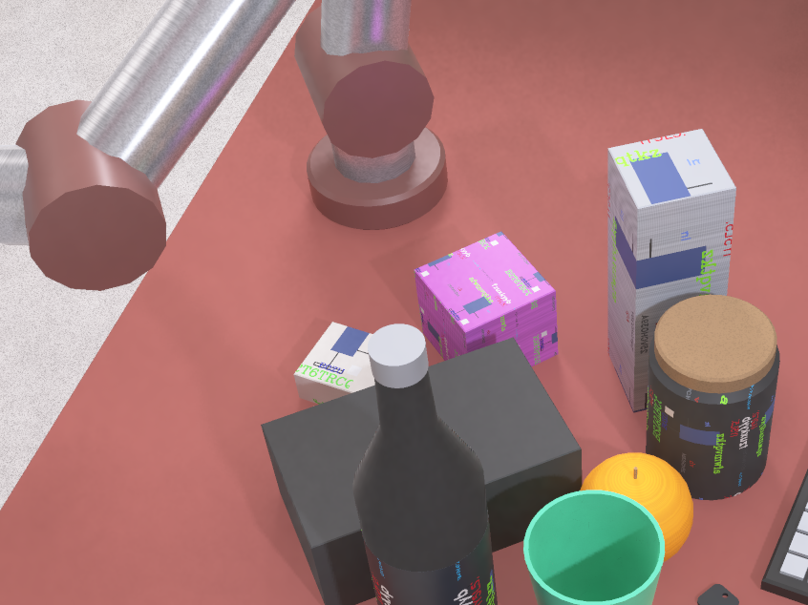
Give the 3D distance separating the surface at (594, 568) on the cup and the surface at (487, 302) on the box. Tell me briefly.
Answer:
That's roughly 0.236 m.
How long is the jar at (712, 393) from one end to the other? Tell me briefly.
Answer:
around 0.148 m
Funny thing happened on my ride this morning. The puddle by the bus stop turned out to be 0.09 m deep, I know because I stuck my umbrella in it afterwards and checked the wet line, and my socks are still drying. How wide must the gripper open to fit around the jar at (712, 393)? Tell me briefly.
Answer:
Probably around 0.085 m.
